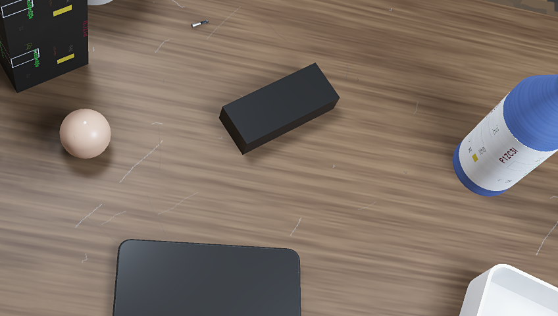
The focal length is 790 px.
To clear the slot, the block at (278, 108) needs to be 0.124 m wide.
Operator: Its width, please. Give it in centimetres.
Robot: 4.7 cm.
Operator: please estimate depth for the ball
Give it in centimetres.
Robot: 65.4 cm.
